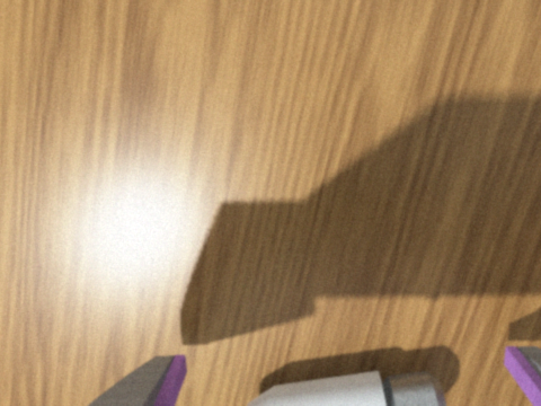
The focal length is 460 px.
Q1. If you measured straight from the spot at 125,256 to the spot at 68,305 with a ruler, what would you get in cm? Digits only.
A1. 2

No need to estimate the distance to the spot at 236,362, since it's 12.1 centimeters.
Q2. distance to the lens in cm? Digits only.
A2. 12.1

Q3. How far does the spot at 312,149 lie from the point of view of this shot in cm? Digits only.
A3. 10.5

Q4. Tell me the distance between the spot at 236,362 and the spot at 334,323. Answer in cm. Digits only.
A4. 2.8

